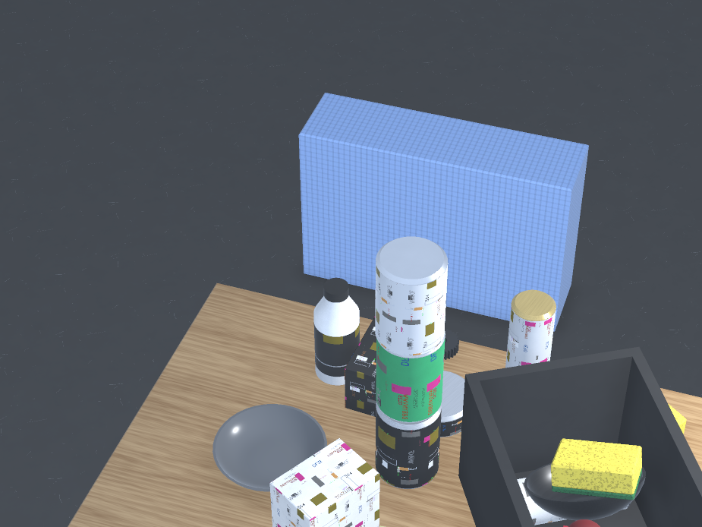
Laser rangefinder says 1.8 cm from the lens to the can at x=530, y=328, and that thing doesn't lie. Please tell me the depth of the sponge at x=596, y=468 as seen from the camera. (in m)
1.52 m
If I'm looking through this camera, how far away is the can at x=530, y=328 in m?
About 1.75 m, going by the photo. Is 1.8 cm a typo?
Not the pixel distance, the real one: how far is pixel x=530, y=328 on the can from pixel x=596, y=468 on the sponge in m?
0.26 m
